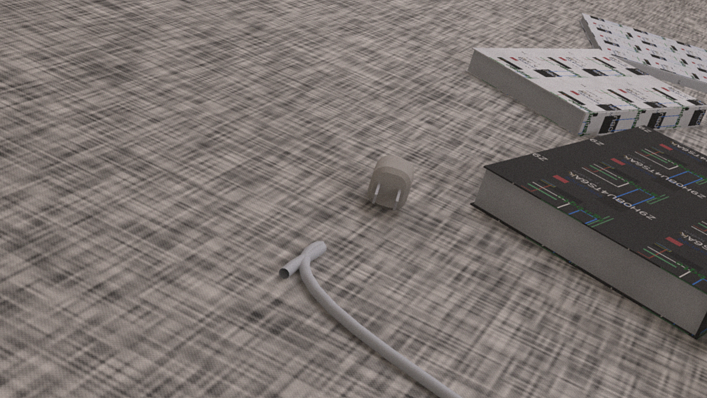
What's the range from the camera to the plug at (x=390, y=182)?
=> approx. 61.3 centimetres
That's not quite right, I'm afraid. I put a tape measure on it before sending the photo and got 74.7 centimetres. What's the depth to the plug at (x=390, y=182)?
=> 74.7 centimetres
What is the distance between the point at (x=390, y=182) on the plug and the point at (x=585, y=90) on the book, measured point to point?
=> approx. 42.4 centimetres
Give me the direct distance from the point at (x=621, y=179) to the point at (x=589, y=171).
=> approx. 2.8 centimetres
